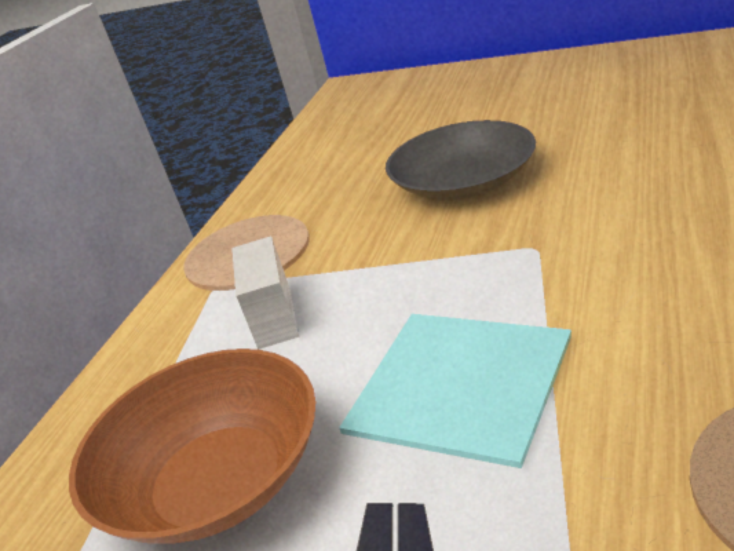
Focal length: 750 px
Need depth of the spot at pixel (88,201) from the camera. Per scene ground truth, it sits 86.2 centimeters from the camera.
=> 86.2 centimeters
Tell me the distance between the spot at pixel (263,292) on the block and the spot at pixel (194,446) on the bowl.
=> about 9.4 centimeters
